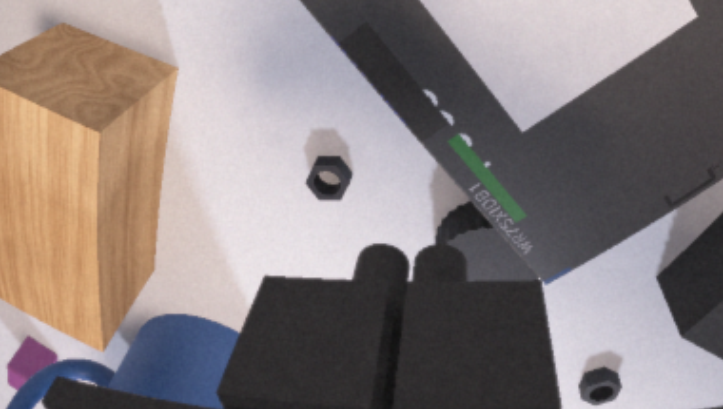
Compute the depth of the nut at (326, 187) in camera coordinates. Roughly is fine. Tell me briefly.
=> Roughly 18 cm.
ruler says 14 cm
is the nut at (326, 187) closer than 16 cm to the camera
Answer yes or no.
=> yes
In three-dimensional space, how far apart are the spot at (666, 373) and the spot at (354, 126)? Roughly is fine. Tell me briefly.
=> Straight line: 13 cm.
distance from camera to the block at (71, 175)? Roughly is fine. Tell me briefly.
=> 11 cm.
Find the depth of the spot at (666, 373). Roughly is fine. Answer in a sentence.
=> The camera is 17 cm from the spot at (666, 373).
